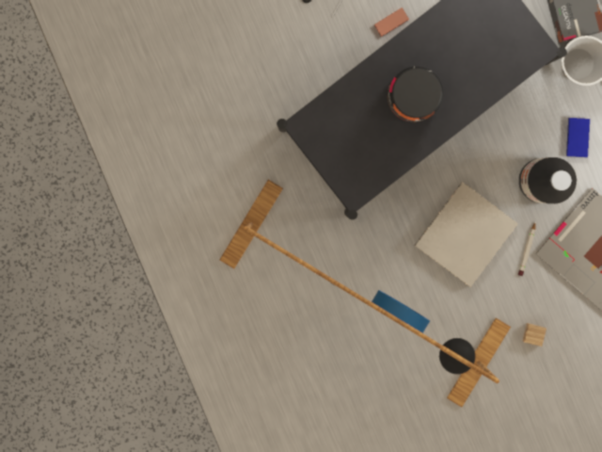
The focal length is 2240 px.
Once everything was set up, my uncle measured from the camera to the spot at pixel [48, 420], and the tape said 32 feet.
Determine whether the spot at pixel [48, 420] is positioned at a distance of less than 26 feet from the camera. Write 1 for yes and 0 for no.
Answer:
0
